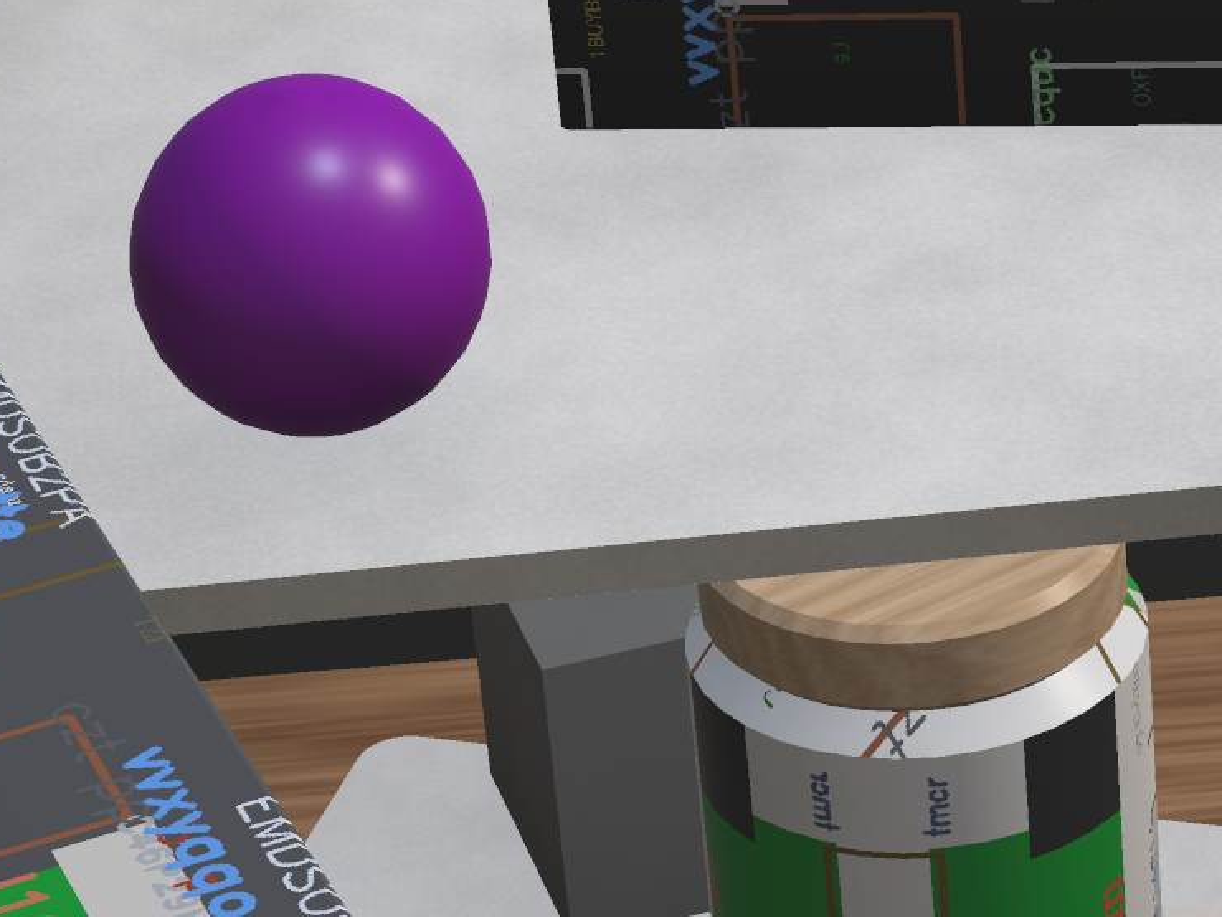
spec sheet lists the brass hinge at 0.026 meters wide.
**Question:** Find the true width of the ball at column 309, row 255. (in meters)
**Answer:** 0.046 m.

